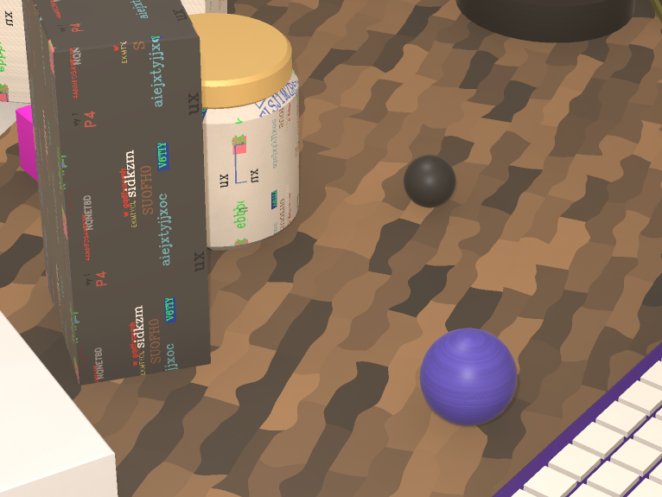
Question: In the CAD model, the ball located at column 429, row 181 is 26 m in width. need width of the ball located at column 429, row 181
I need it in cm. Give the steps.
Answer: 26 m can't be right, so I'll go by the picture.
Distance from the camera ≈ 101.8 cm
Endpoints: (404, 181), (455, 181)
Span in pixels = 455 - 404 = 51 px
Focal length ≈ 2000 px
True span = distance from the camera * span in pixels / focal length = 101.8 * 51 / 2000 = 2.6 cm
